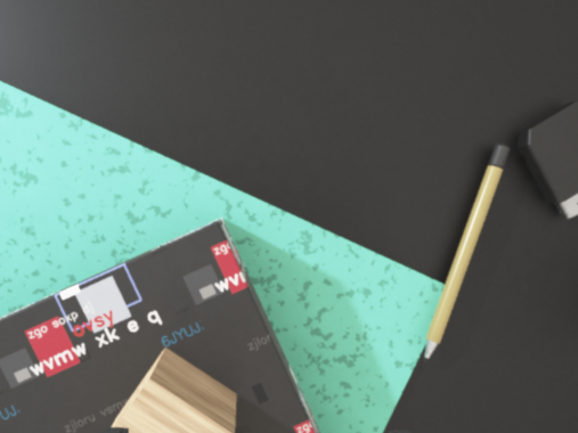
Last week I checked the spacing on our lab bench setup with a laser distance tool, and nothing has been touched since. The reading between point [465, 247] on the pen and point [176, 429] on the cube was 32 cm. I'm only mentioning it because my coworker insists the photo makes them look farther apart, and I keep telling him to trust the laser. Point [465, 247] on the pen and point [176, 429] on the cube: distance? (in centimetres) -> A straight line from point [465, 247] on the pen to point [176, 429] on the cube would be 32 cm long.
